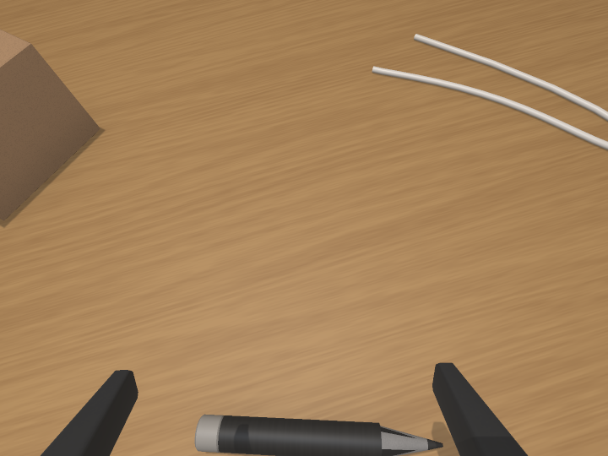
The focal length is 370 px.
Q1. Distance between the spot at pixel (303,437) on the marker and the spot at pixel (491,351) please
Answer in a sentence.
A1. I get 12.7 cm.

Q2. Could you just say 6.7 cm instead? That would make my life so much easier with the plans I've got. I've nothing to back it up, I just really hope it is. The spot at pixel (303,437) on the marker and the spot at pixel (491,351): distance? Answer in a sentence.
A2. I get 12.7 cm.

